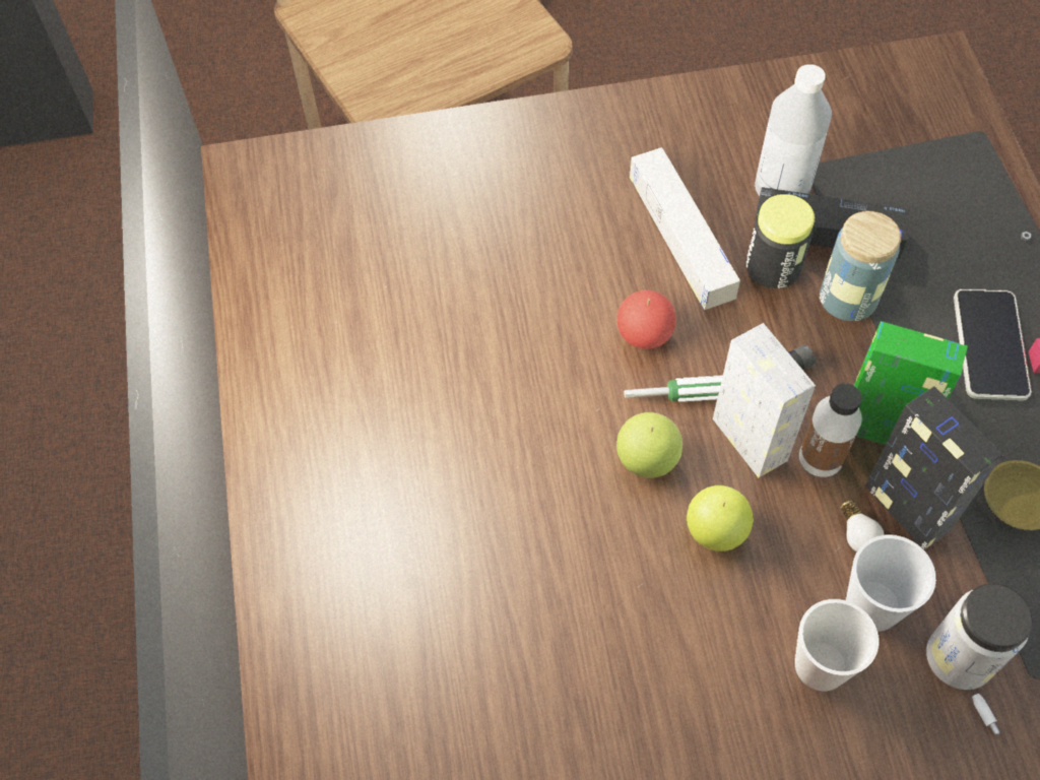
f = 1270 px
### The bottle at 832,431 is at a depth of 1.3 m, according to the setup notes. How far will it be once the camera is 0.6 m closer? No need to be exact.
That comes to 0.7 m.

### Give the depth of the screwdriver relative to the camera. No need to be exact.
1.4 m from the camera.

